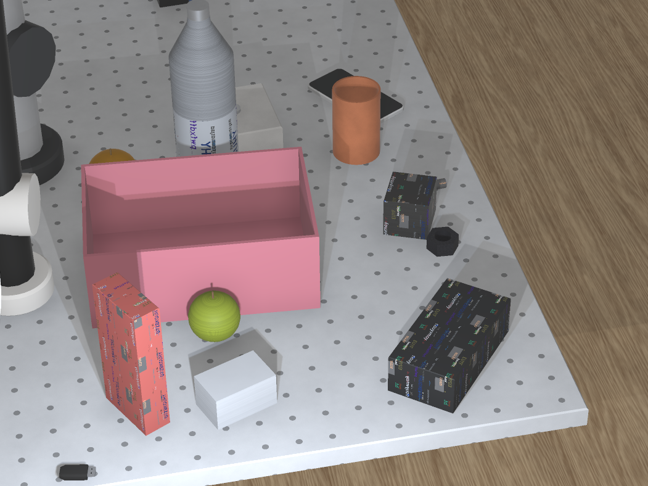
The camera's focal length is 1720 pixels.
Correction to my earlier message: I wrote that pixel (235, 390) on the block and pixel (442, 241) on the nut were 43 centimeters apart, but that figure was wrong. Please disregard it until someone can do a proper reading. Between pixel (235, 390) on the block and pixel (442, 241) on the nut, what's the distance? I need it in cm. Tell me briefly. They're about 42 centimeters apart.
